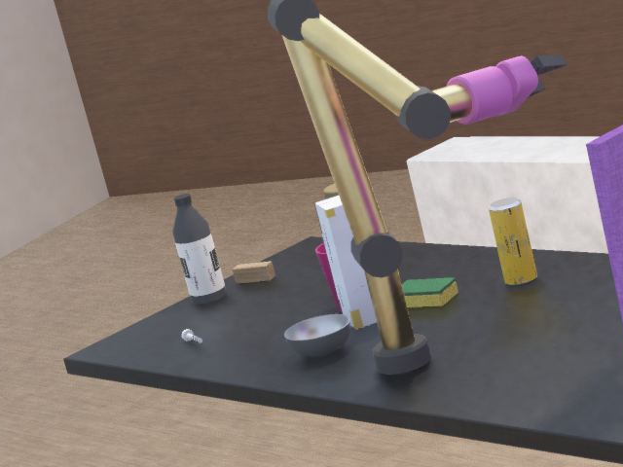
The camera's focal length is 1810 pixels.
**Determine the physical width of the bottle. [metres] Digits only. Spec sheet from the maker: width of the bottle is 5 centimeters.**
0.05

